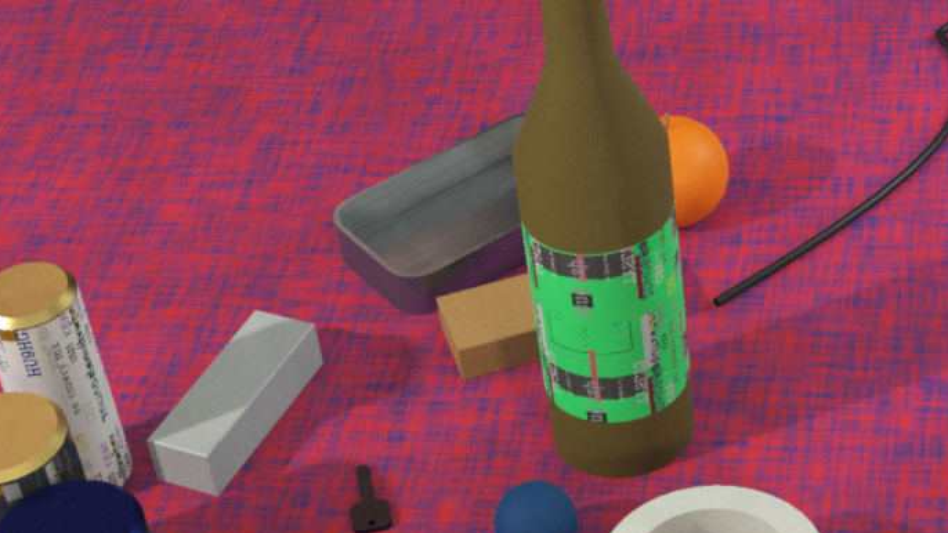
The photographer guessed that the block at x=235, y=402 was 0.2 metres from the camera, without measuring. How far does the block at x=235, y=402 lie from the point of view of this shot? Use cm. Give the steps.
Actual span ≈ 4.8 cm
Opposite edges: (202, 375), (270, 428)
Span in pixels = √((270 − 202)² + (428 − 375)²) = 86 px
Focal length ≈ 2380 px
Depth = focal length × actual span / span in pixels = 2380 × 4.8 / 86 = 132.8 cm
